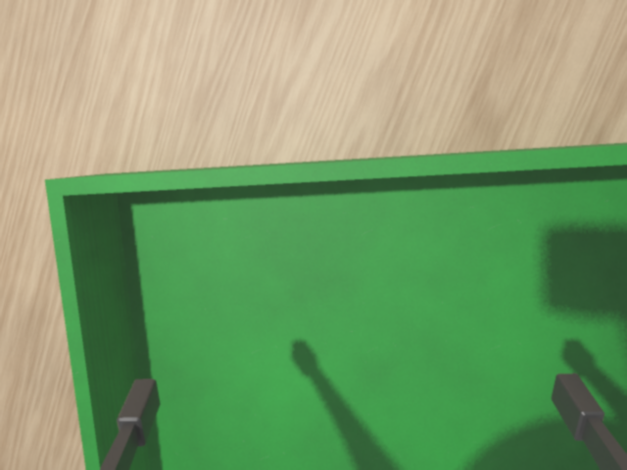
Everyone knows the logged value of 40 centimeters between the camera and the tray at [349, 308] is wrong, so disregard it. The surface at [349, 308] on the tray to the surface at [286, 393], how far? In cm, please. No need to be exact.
5 centimeters.
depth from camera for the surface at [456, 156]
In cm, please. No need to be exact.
18 centimeters.
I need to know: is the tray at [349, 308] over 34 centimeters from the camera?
No.
